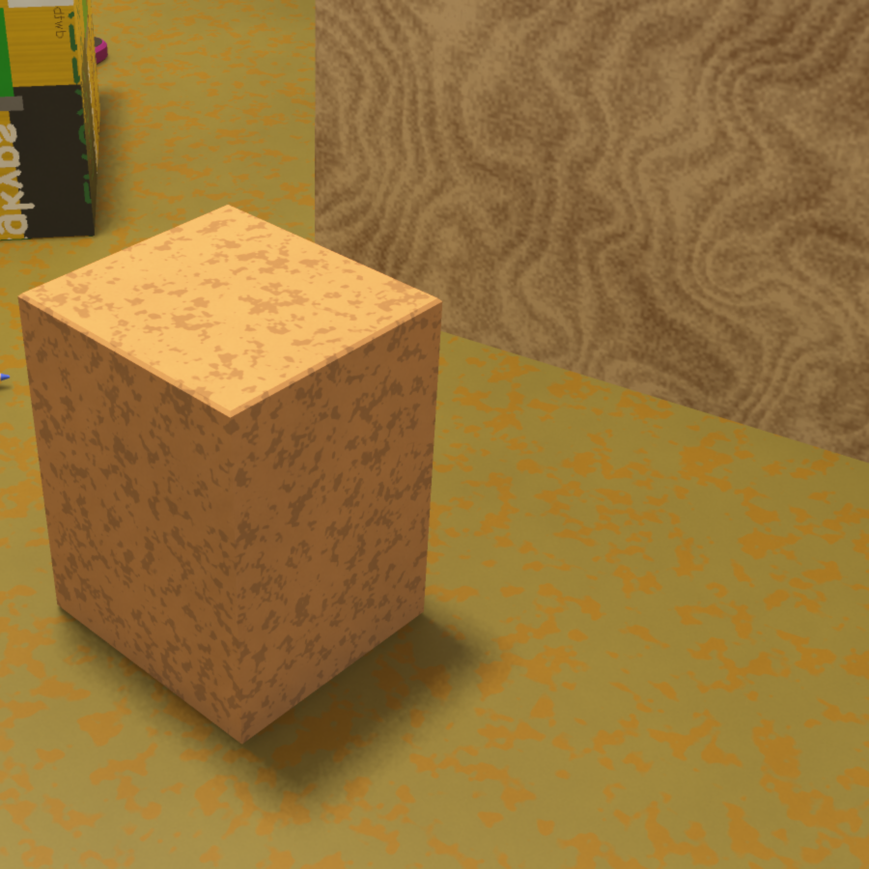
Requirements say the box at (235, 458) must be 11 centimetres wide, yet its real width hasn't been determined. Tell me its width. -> Maybe 9.3 centimetres.
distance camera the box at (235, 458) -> Depth: 28.6 centimetres.
